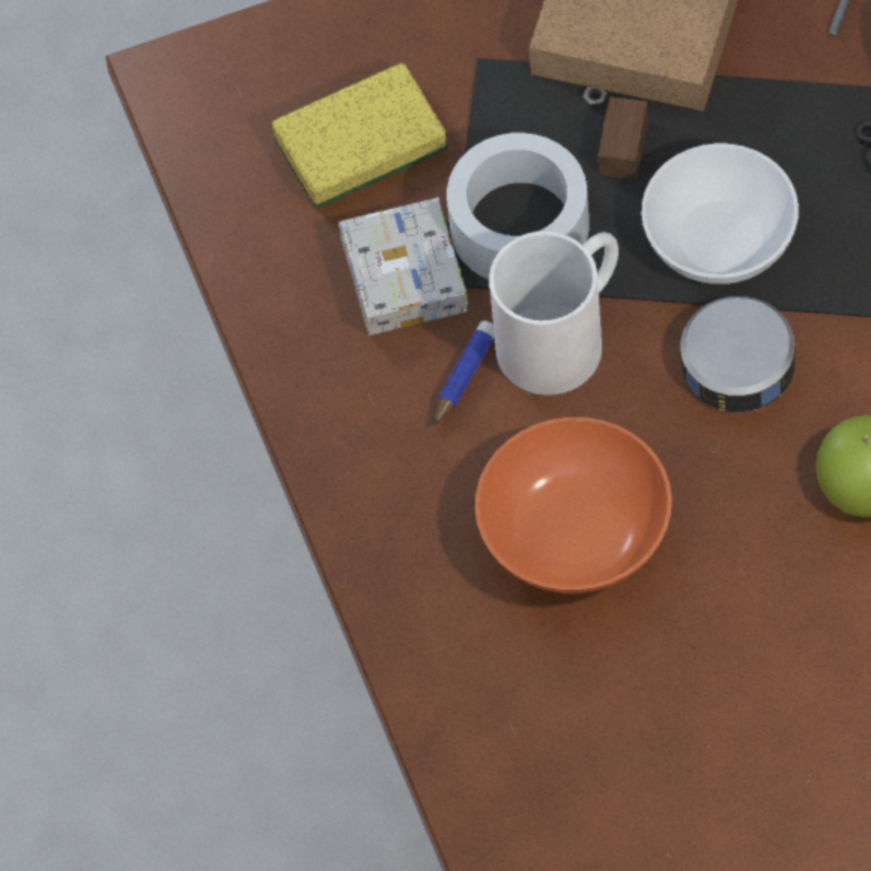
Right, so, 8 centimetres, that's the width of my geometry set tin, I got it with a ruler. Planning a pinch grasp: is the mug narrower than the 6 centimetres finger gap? No.
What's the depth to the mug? That's 515 centimetres.
